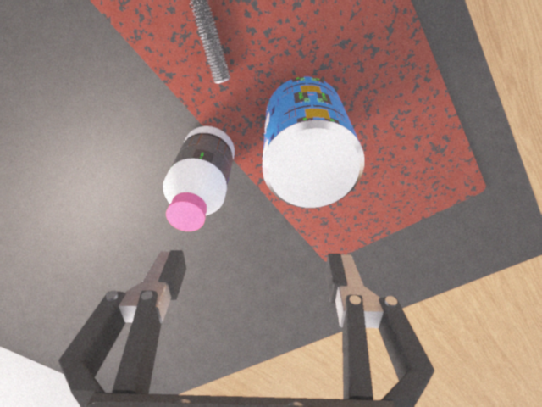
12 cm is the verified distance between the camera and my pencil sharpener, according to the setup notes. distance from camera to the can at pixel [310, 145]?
22.3 cm
